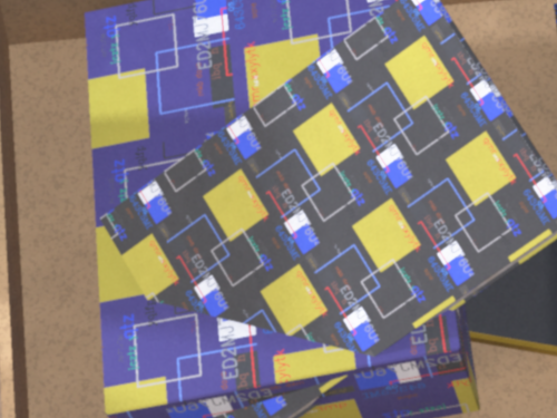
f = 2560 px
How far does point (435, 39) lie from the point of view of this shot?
The depth of point (435, 39) is 1089 millimetres.
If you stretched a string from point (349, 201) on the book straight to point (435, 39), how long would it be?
A straight line from point (349, 201) on the book to point (435, 39) would be 78 millimetres long.
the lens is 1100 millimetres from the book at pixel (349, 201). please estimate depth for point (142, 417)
Seen from the camera, point (142, 417) lies at a depth of 1110 millimetres.
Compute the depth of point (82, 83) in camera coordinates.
Seen from the camera, point (82, 83) lies at a depth of 1271 millimetres.
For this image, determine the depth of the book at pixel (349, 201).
The book at pixel (349, 201) is at a depth of 1100 millimetres.
